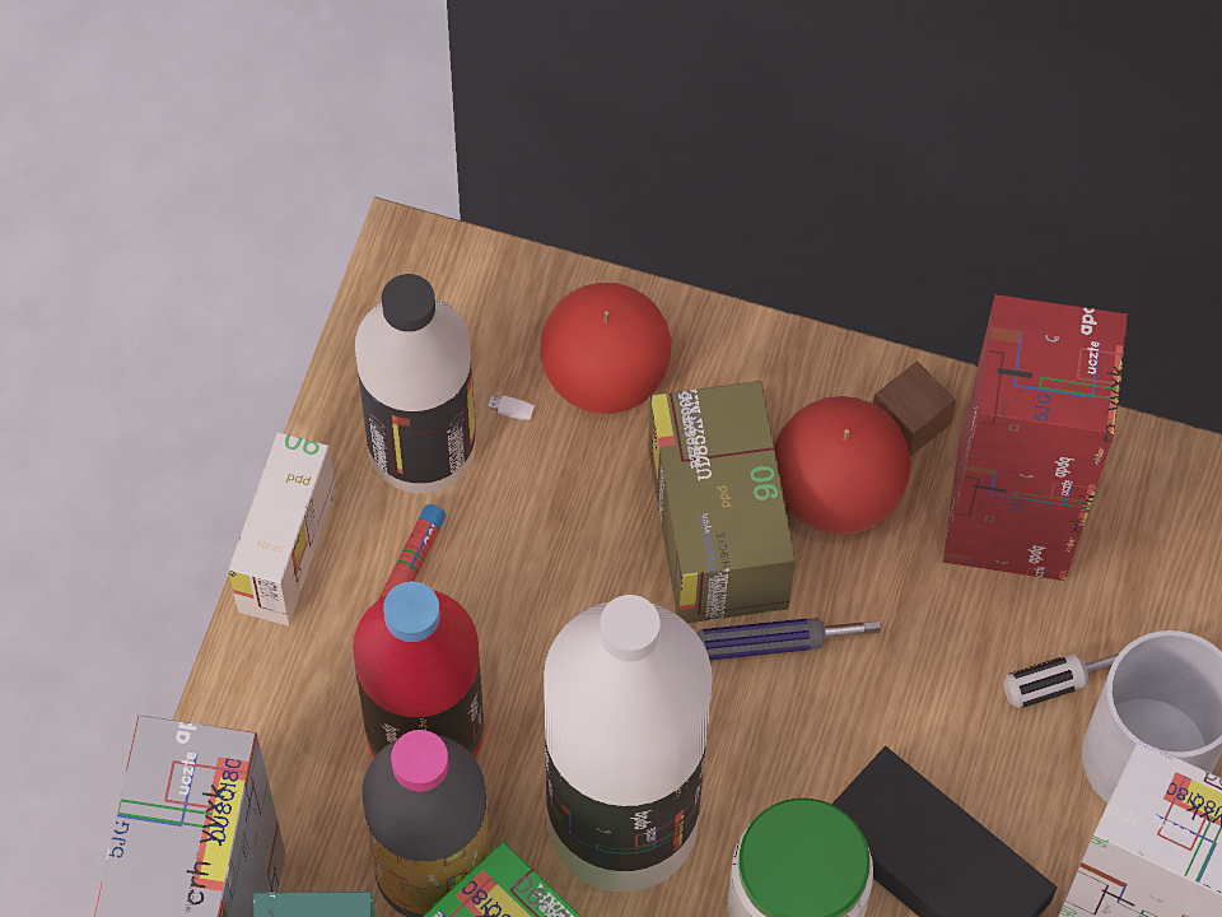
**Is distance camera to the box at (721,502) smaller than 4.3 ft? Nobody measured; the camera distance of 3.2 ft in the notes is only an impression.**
No.

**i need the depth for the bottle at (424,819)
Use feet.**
6.2

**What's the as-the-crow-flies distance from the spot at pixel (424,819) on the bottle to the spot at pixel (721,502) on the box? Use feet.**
0.9

